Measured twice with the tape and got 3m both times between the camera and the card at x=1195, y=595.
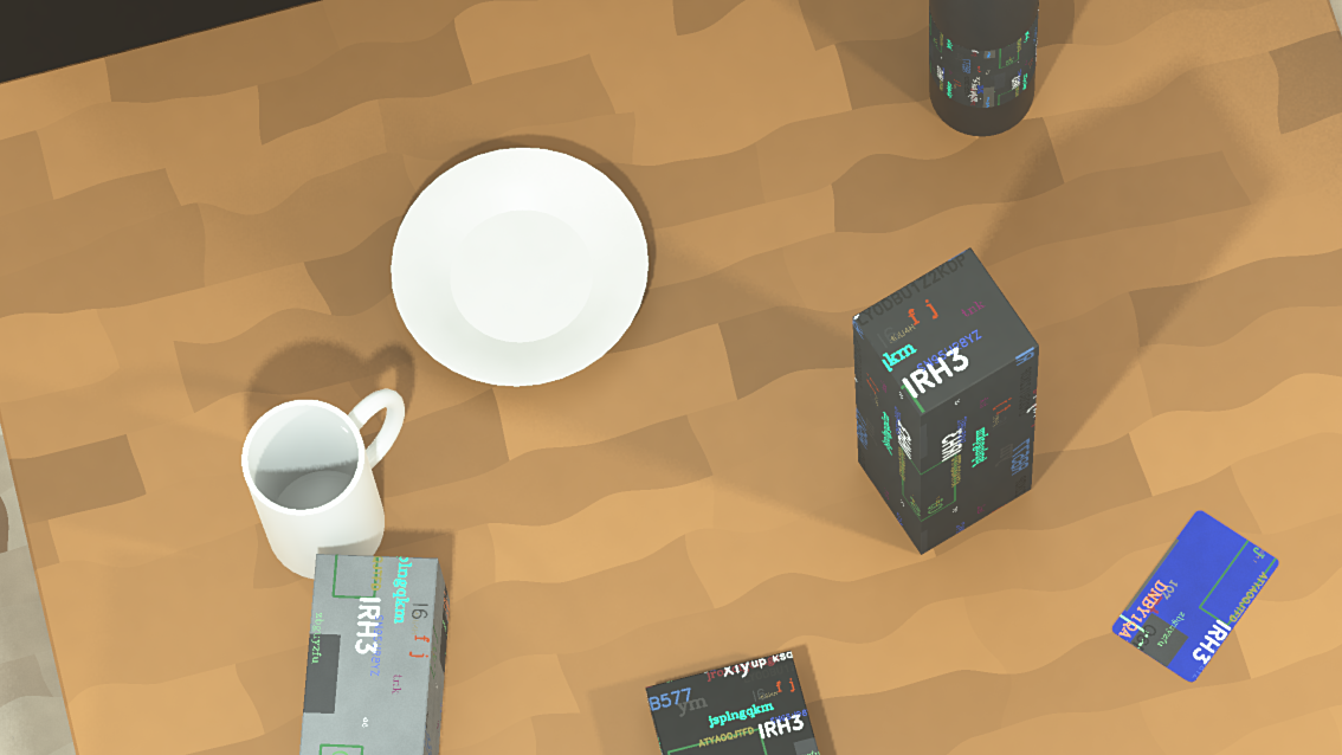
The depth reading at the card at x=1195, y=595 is 3m.
